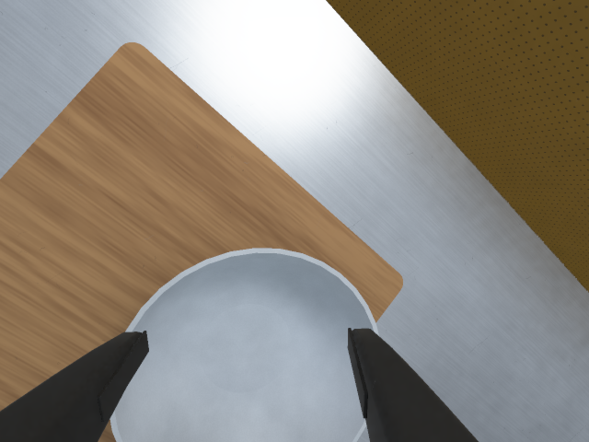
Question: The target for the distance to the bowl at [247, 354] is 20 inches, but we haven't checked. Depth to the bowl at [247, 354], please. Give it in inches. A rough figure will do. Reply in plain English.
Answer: Along the camera's viewing axis, the bowl at [247, 354] is 11 inches out.

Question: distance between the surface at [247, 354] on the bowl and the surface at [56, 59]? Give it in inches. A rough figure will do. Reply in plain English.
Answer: The distance from the surface at [247, 354] on the bowl to the surface at [56, 59] is 9 inches.

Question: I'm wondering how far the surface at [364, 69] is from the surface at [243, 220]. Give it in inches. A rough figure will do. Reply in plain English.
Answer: The distance from the surface at [243, 220] to the surface at [364, 69] is 6 inches.

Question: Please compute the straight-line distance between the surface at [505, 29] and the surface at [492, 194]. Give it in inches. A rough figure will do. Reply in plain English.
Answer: A straight line from the surface at [505, 29] to the surface at [492, 194] would be 13 inches long.

